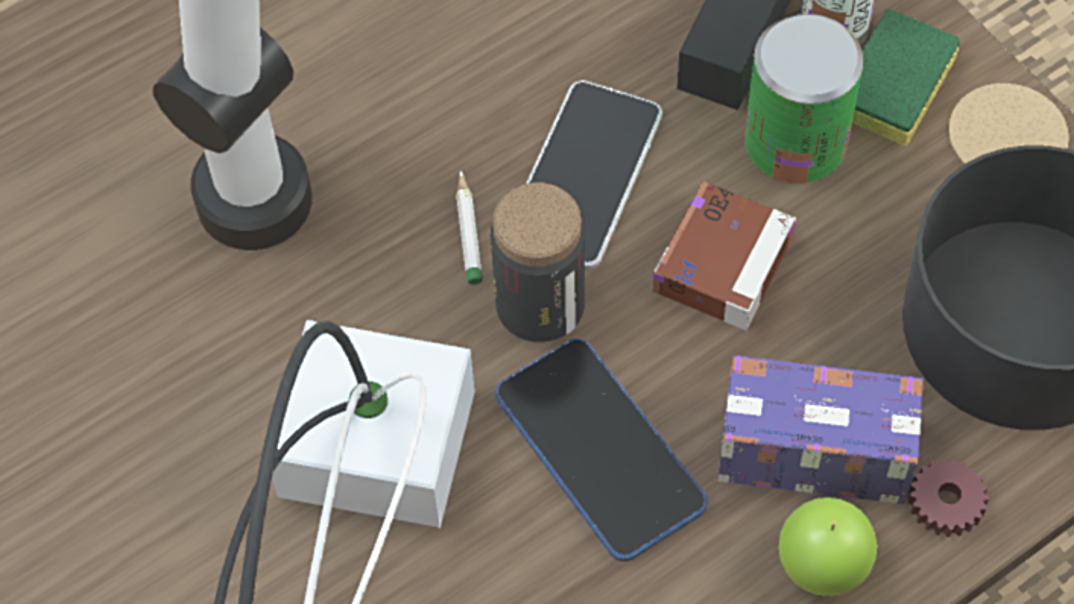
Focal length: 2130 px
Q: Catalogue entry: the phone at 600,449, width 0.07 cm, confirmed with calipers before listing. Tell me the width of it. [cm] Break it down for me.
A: 0.07 cm can't be right, so I'll go by the picture.
Depth ~ 141.5 cm
Edges: (556, 481), (644, 416)
Size in the image = sqrt((644 - 556)**2 + (481 - 416)**2) = 109 px
Actual size = depth * size in the image / focal length = 141.5 * 109 / 2130 = 7.2 cm
